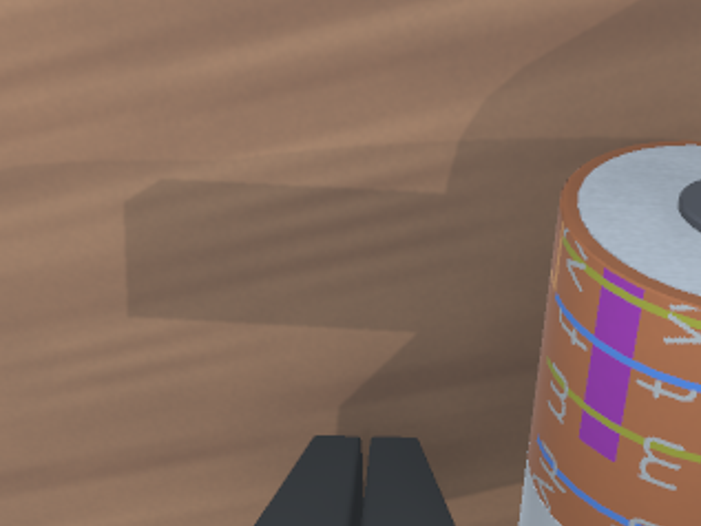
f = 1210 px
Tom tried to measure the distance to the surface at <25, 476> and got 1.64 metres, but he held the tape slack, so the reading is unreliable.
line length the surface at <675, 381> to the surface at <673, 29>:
0.04 metres
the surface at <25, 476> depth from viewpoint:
0.16 metres
